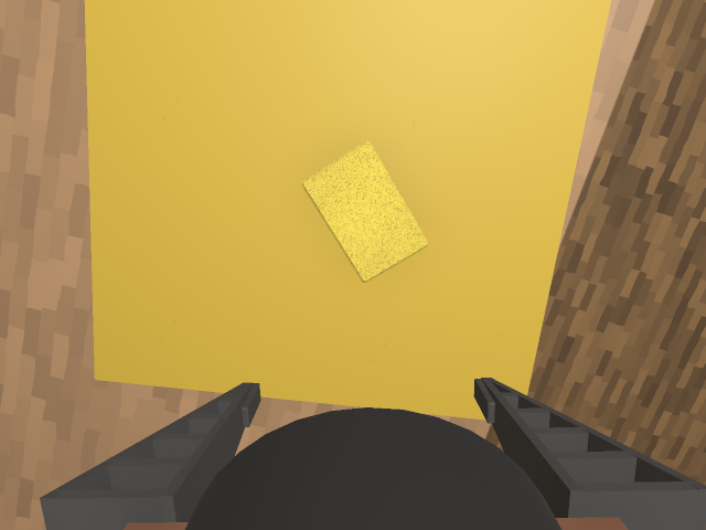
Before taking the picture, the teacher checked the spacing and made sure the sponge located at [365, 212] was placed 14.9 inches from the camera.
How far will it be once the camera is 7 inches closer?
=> 7.9 inches.
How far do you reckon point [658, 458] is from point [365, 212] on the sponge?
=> 53.8 inches.
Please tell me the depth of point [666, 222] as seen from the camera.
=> 42.8 inches.
